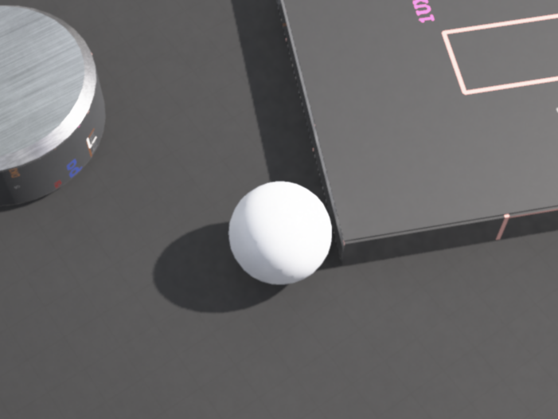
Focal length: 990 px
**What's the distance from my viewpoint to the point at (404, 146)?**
40.7 cm

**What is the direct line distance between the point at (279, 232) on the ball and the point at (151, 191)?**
7.7 cm

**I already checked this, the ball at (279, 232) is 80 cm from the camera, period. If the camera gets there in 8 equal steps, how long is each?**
10 cm

